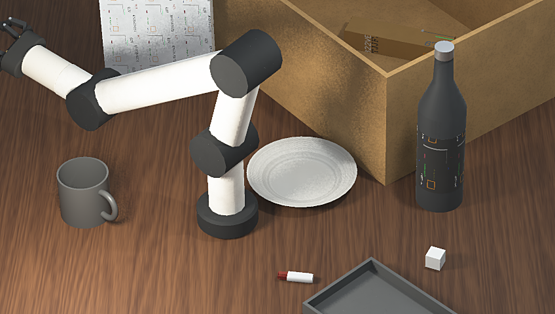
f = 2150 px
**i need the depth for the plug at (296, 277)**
11 ft

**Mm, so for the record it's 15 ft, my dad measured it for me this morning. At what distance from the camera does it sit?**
15 ft

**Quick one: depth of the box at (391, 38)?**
17 ft

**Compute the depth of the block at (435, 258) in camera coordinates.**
15 ft

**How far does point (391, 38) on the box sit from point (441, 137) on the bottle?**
2 ft

